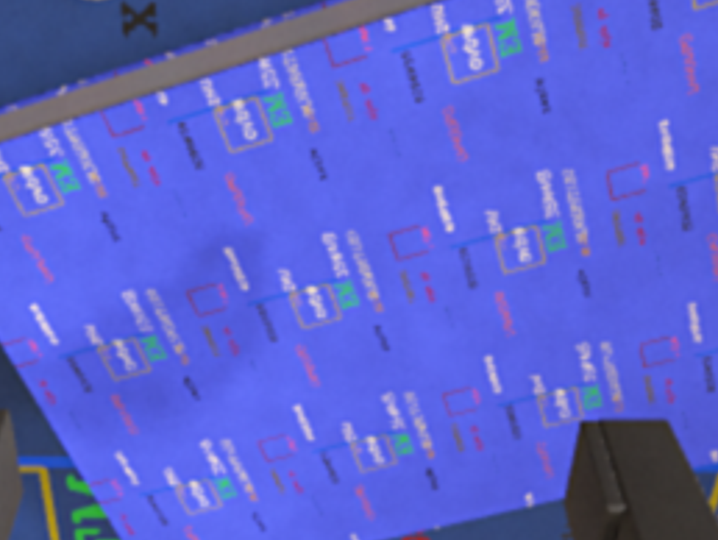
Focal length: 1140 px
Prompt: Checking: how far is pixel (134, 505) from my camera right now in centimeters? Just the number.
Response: 32.9

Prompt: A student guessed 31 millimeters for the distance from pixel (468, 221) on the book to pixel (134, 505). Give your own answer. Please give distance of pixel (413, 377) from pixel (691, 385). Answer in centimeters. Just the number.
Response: 7.6

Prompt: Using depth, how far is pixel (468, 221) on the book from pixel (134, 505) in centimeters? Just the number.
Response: 13.2

